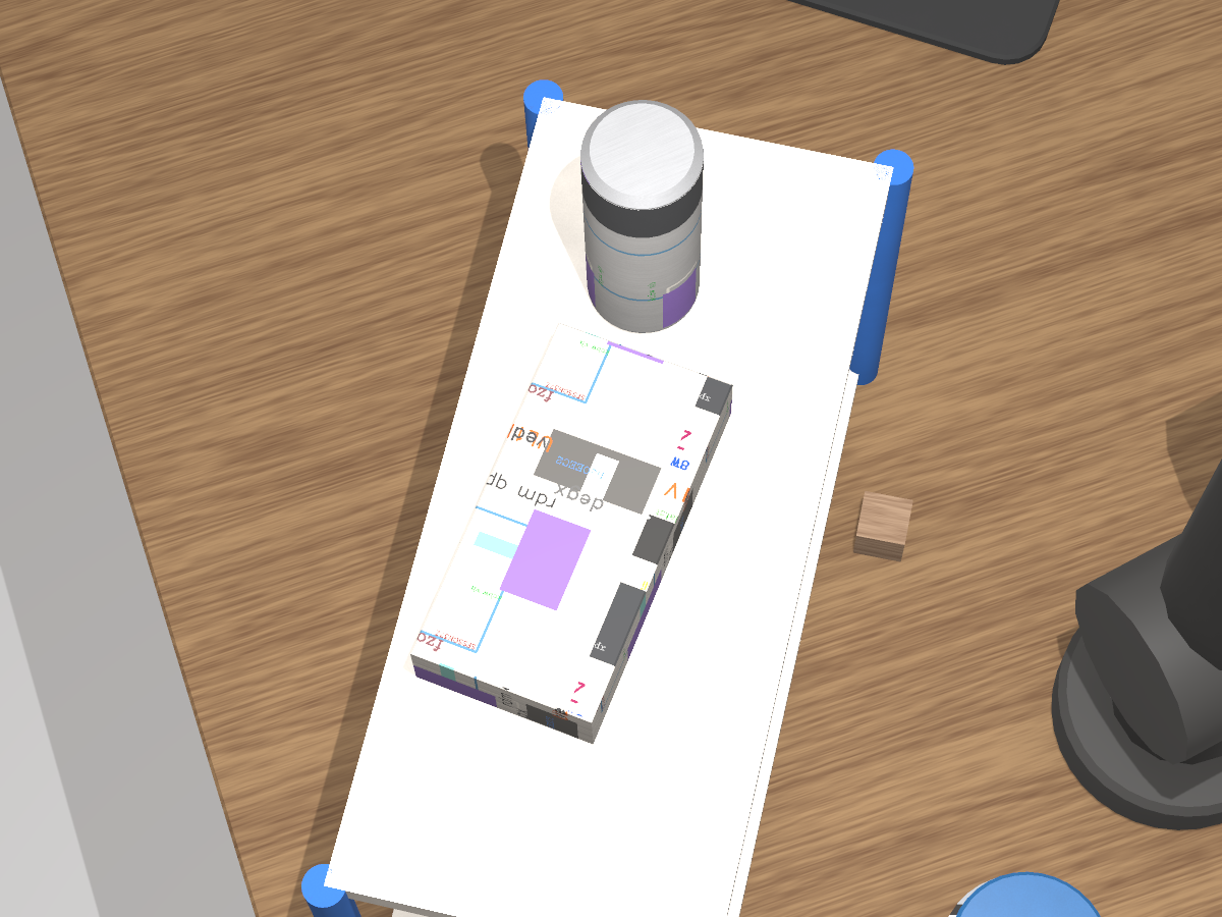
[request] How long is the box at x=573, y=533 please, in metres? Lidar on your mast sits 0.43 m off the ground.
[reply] Along its longest axis, the box at x=573, y=533 measures 0.17 m.
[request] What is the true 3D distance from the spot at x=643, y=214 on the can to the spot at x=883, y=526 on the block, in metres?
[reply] The Euclidean distance from the spot at x=643, y=214 on the can to the spot at x=883, y=526 on the block measures 0.36 m.
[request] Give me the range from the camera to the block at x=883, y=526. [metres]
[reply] The block at x=883, y=526 sits 1.51 m from the camera.
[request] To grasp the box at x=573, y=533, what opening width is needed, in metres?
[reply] For the box at x=573, y=533, the width is 0.09 m.
